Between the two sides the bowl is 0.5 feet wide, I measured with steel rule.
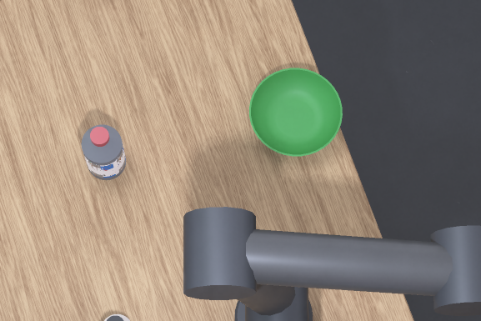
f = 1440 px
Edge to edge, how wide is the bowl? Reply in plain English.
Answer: 0.5 feet
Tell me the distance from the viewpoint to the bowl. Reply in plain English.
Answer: That's 7.9 feet.
